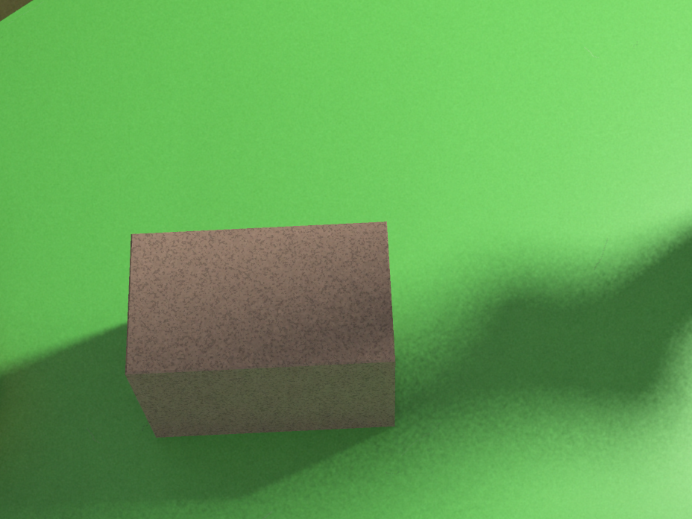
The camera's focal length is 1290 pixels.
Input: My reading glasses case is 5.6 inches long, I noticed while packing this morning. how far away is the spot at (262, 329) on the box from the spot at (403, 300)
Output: ~4.7 inches
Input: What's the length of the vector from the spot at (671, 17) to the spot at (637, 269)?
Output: ~6.5 inches
